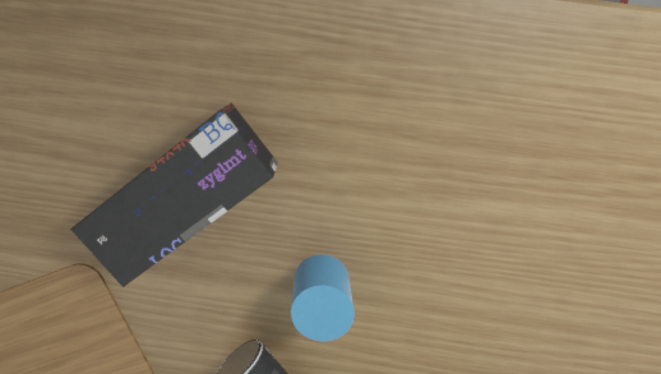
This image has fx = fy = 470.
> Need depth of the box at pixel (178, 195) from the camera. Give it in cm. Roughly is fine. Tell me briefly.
Looks like 17 centimeters.
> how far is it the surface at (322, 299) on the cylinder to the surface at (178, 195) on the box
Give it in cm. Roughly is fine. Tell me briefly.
It comes to 7 centimeters.
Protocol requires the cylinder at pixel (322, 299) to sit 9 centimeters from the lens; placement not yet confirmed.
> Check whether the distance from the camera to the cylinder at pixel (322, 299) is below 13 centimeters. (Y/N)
N
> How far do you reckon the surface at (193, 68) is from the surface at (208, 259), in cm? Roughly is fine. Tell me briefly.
It's about 8 centimeters.
